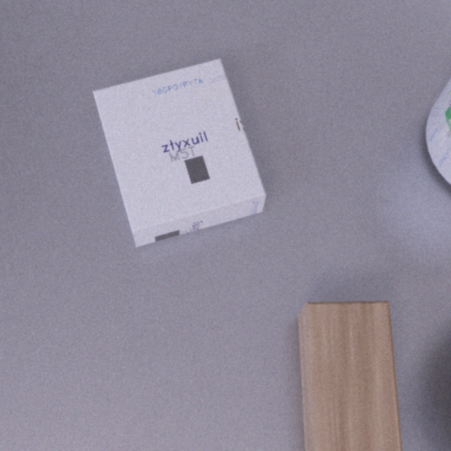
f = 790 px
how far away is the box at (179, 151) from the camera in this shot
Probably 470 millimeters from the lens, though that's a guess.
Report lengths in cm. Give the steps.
Physical size ≈ 7.0 cm
Edges: (114, 169), (244, 132)
Apparent size = sqrt((244 - 114)^2 + (169 - 132)^2) = 135 px
Distance from the camera = focal length * physical size / apparent size = 790 * 7.0 / 135 = 41.0 cm
